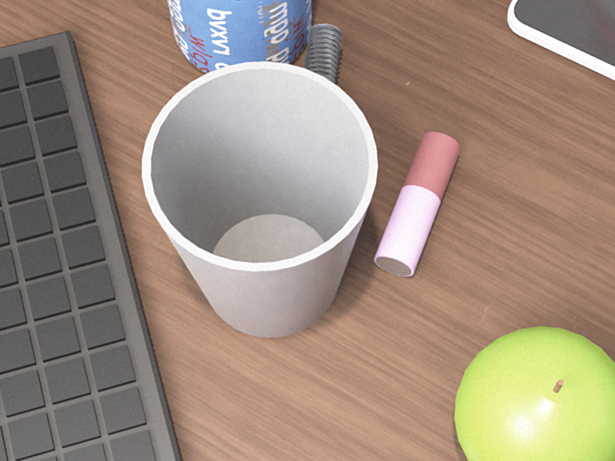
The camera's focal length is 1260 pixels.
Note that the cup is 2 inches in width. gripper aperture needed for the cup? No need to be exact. 2 inches
